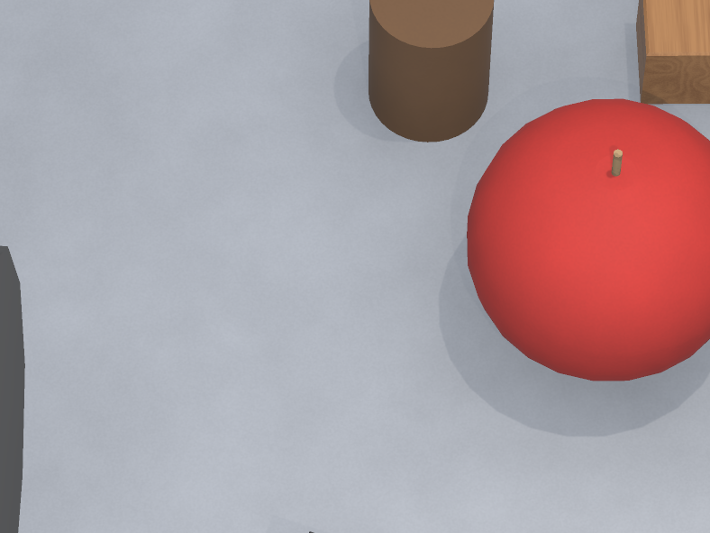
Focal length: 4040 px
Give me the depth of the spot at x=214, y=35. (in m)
Looks like 1.229 meters.
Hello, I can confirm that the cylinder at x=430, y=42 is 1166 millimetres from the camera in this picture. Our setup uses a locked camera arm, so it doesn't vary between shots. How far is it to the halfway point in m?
That would be 0.583 meters.
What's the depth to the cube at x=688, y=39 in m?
The depth is 1.195 meters.
